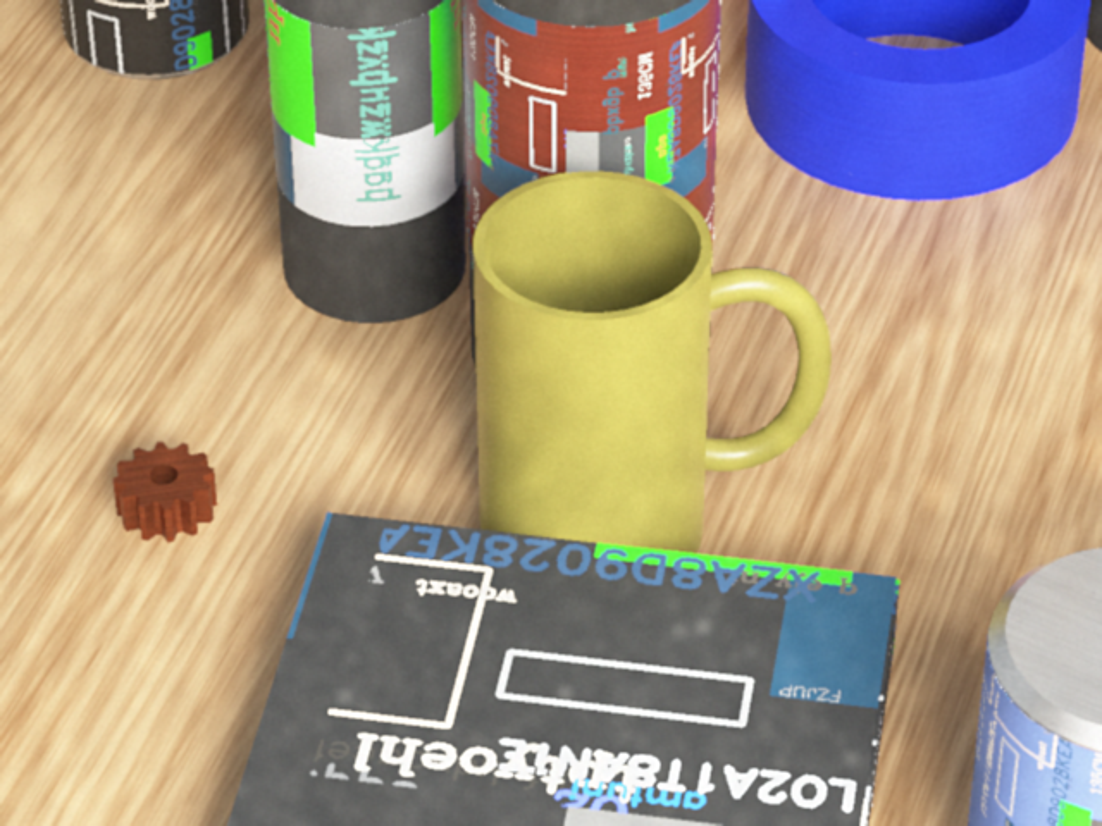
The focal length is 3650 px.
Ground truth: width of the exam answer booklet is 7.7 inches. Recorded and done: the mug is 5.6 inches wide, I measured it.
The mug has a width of 5.6 inches.
